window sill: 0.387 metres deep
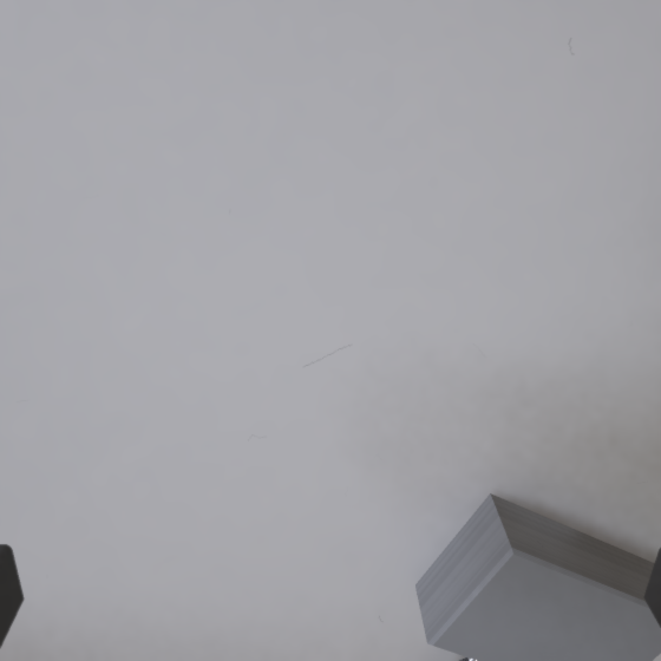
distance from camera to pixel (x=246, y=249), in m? 0.203 metres
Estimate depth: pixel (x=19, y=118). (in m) 0.182 metres
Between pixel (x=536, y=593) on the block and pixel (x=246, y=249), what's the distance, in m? 0.155 metres
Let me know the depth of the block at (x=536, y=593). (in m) 0.235 metres
